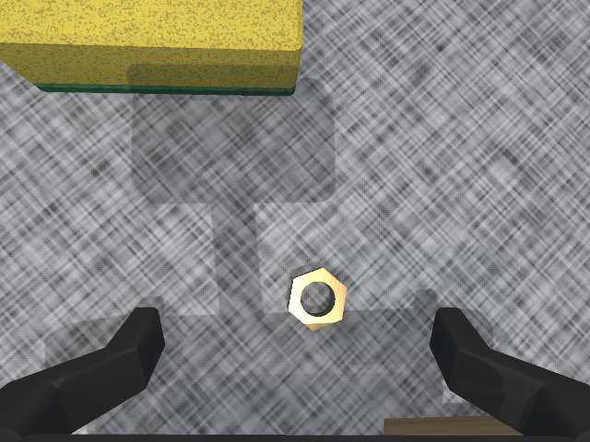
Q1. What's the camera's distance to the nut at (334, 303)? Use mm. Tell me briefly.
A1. Along the camera's viewing axis, the nut at (334, 303) is 133 mm out.

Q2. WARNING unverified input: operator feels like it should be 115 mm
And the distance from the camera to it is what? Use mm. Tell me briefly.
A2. Measured from the camera, the nut at (334, 303) is 133 mm away.

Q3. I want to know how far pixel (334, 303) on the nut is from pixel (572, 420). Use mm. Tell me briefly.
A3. The 3D distance between pixel (334, 303) on the nut and pixel (572, 420) comes to 70 mm.

